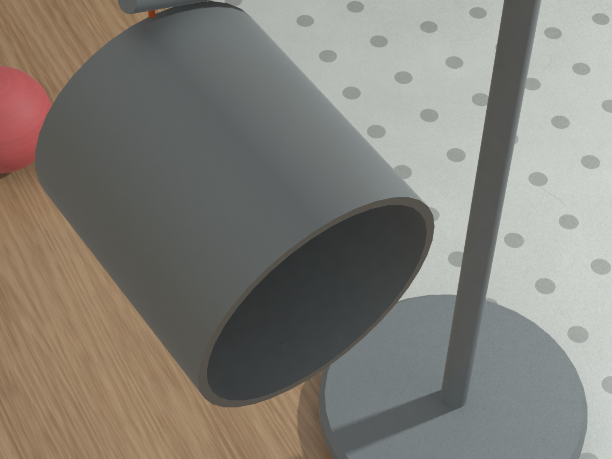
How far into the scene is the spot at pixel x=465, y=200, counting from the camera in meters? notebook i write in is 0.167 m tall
Roughly 0.888 m from the viewpoint.
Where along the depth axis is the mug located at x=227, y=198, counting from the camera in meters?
The depth is 0.41 m.
